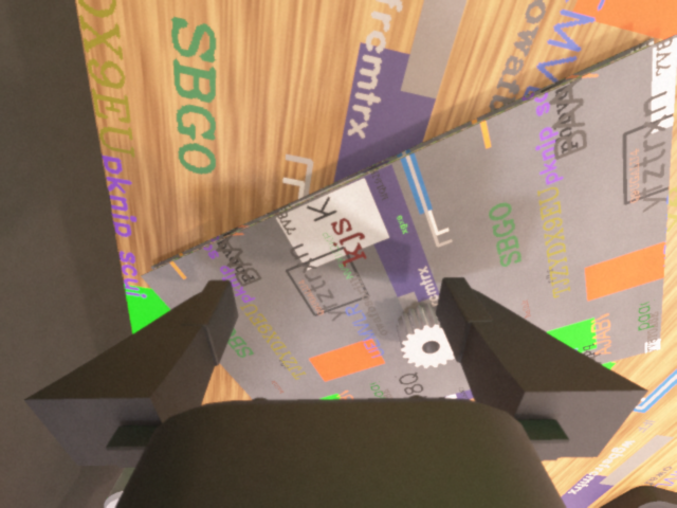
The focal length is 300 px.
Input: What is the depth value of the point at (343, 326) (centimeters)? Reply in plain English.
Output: In camera coordinates, the point at (343, 326) has a depth of 16.1cm.
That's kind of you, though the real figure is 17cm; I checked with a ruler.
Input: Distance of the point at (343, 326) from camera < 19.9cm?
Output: Yes.
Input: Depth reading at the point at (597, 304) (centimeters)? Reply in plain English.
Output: The camera is separated from the point at (597, 304) by 16.1cm.
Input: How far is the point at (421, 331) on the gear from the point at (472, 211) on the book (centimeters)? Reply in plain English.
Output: Taking depth into account, the point at (421, 331) on the gear and the point at (472, 211) on the book are 6.2cm apart.
